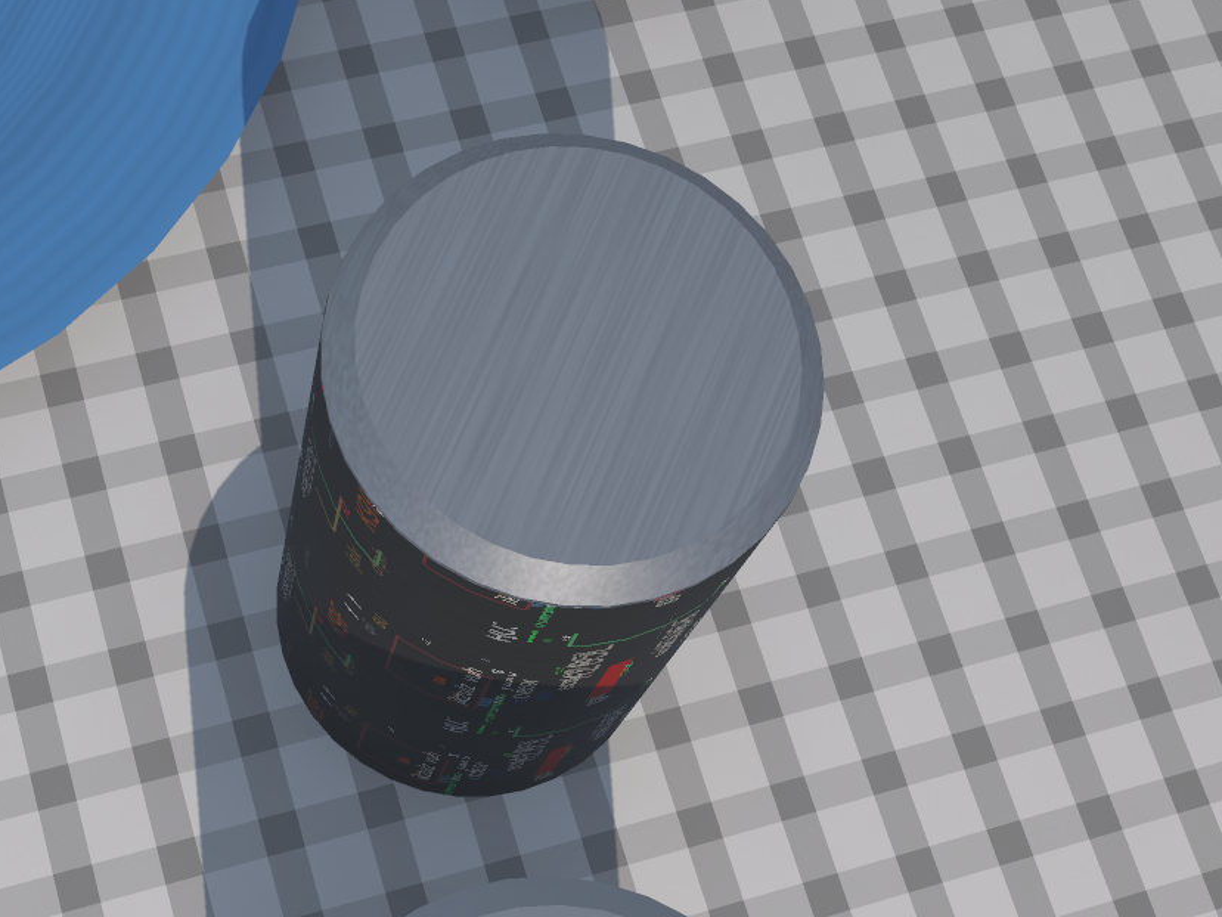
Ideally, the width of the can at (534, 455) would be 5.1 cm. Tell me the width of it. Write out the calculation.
Distance from the camera: about 31.0 cm
Edge pixels: (325, 310), (710, 606)
Size in pixels = sqrt((710 - 325)^2 + (606 - 310)^2) = 486 px
Focal length: about 2380 px
Actual size = distance from the camera * size in pixels / focal length = 31.0 * 486 / 2380 = 6.3 cm
